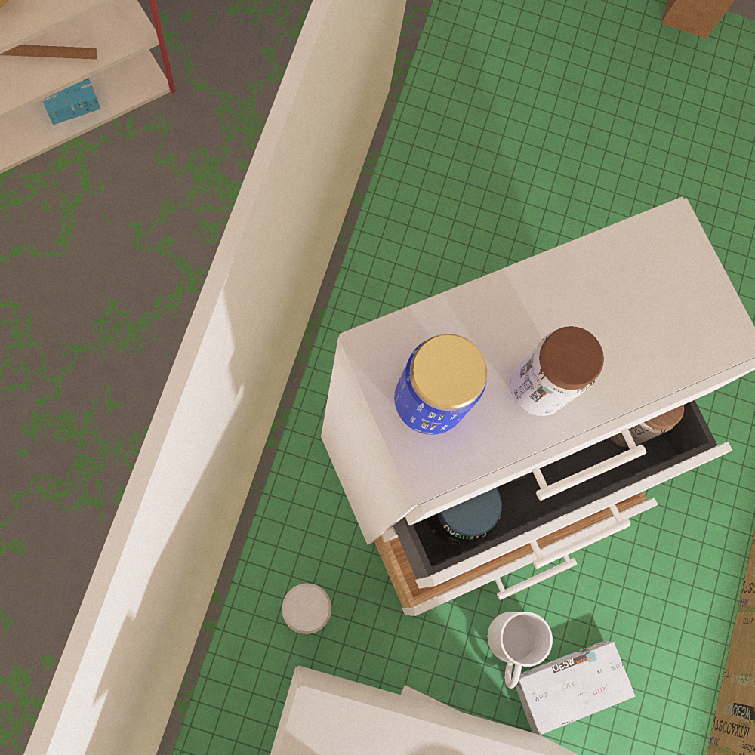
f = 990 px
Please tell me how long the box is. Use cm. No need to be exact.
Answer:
about 17 centimeters
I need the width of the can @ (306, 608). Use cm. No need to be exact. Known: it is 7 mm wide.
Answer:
It looks closer to 7 centimeters, so I'd double-check that 7 mm.
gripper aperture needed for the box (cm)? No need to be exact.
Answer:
about 9 centimeters
